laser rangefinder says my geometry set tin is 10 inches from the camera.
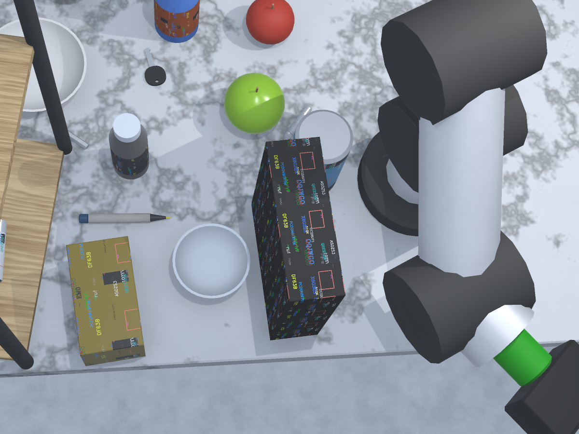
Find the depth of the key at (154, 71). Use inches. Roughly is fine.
48 inches from the camera.
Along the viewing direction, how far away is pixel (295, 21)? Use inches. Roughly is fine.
Pixel (295, 21) sits about 50 inches away.
